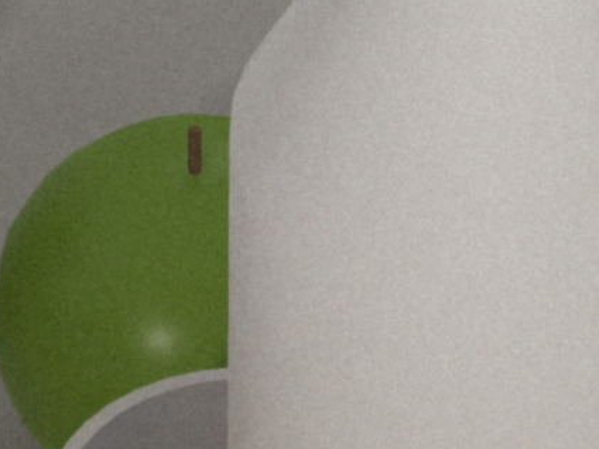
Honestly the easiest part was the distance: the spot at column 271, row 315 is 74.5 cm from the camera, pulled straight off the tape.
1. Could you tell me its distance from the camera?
74.5 cm
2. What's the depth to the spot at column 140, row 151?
100.1 cm
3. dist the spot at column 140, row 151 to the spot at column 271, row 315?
25.8 cm
